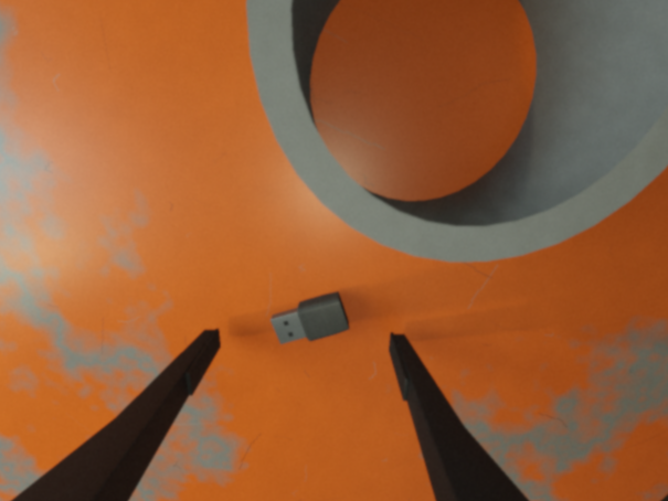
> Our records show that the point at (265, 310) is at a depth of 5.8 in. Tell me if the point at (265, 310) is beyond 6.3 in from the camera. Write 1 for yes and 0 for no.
0
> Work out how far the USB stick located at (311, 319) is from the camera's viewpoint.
5.4 in
